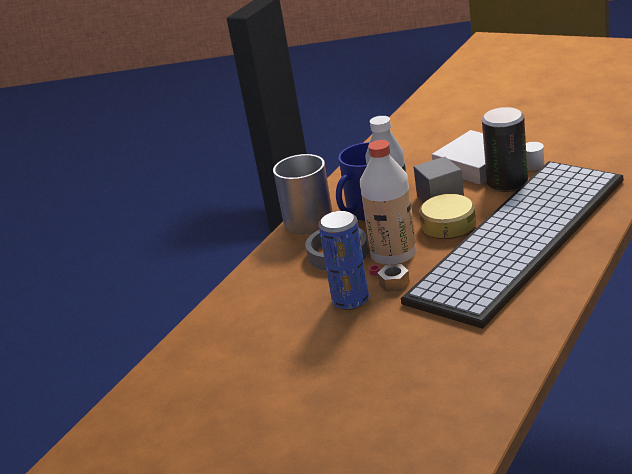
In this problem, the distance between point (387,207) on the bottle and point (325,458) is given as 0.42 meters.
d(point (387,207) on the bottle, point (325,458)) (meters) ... 0.42
